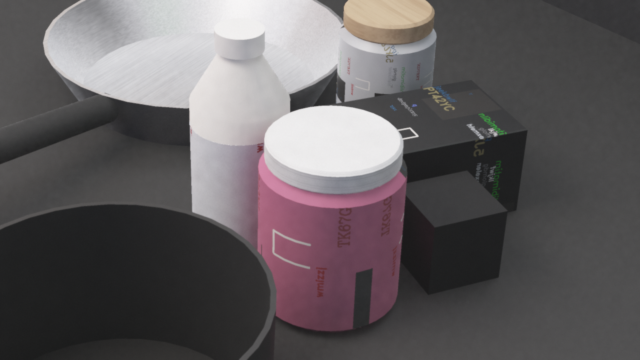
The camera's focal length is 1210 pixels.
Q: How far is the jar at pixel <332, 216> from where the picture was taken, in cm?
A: 66.5cm
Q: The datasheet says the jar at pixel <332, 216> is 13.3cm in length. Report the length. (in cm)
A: 13.3cm
